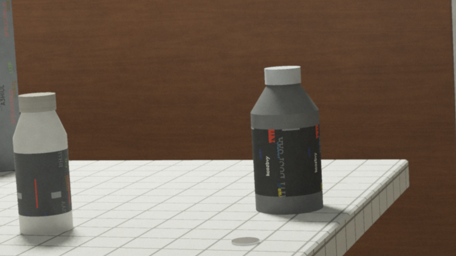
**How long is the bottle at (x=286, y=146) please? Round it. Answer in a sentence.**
The overall length of the bottle at (x=286, y=146) works out to 5 inches.

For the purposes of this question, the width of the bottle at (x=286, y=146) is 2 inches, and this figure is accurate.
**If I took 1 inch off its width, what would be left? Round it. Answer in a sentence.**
That comes to 1 inch.

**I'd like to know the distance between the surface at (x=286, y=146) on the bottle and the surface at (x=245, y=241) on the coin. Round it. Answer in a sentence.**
A string stretched from the surface at (x=286, y=146) on the bottle to the surface at (x=245, y=241) on the coin would measure 4 inches.

